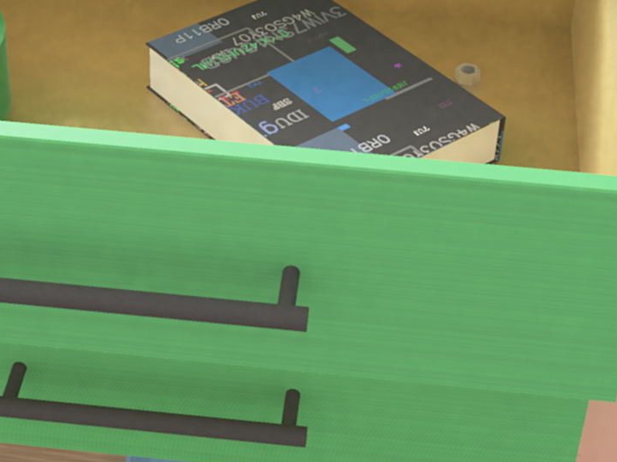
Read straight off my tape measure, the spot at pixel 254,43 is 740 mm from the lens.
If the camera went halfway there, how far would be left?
370 mm
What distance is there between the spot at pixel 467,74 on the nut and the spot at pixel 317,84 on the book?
83 mm
